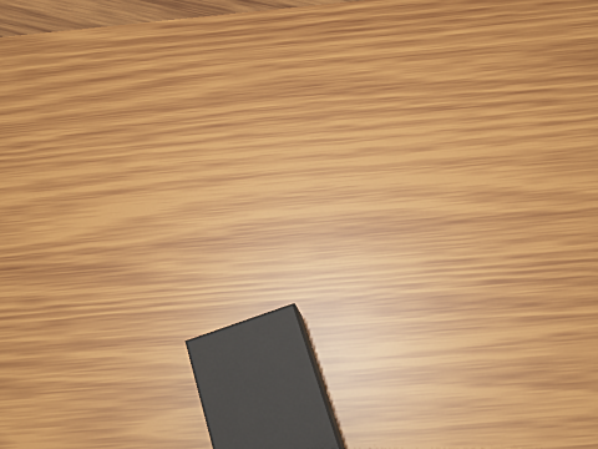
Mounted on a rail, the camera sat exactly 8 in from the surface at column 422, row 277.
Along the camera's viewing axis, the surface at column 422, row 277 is 8 in out.
